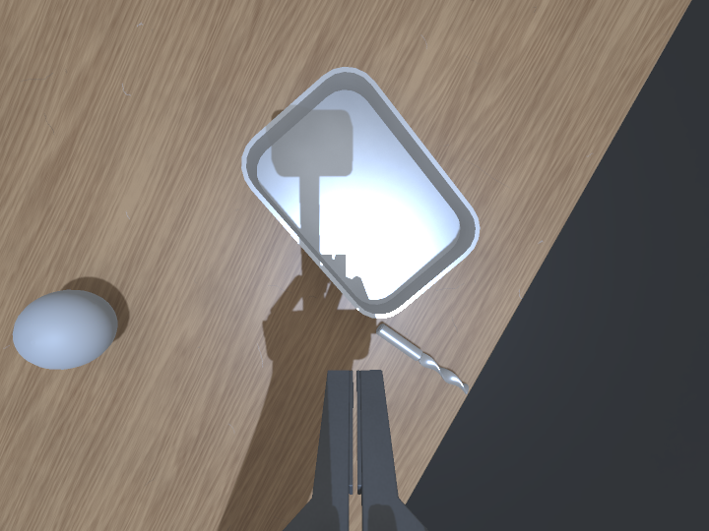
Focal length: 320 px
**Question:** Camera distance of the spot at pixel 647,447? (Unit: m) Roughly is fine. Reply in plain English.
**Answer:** I'd say 1.27 meters.

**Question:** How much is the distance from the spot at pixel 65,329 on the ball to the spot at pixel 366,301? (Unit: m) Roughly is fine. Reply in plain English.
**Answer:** Straight line: 0.21 meters.

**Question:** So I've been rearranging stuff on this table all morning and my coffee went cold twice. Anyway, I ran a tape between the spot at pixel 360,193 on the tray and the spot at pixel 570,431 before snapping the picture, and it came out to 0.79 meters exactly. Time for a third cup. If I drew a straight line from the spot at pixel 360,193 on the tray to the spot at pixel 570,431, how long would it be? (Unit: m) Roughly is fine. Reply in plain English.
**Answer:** It comes to 0.79 meters.

